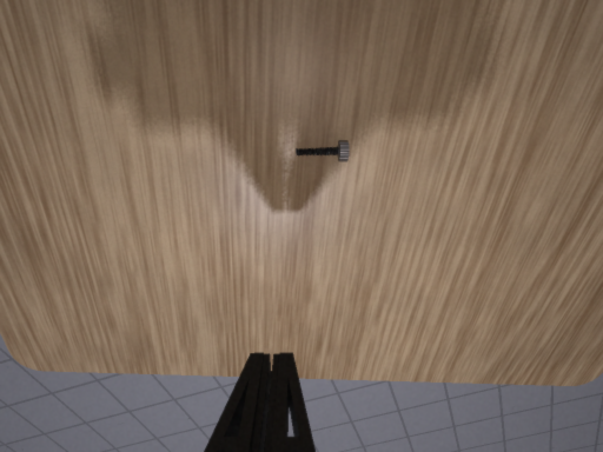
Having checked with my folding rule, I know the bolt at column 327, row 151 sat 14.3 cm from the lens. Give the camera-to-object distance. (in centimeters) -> 14.3 centimeters
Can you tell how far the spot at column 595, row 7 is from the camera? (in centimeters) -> 12.6 centimeters
